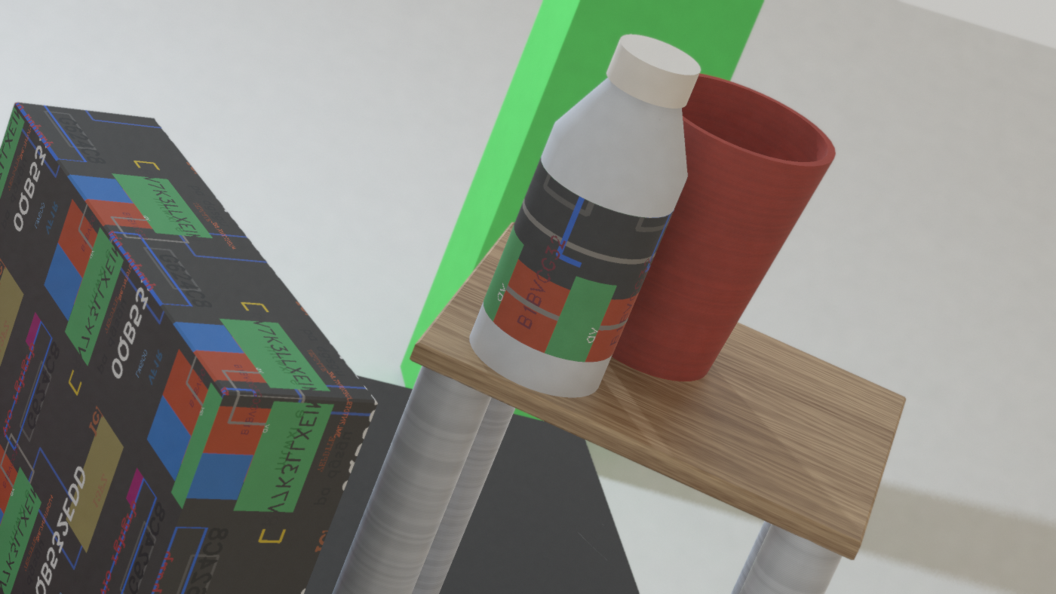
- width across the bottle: 50mm.
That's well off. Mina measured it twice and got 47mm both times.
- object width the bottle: 47mm.
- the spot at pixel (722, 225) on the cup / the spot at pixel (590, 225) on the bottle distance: 60mm.
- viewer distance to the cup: 969mm.
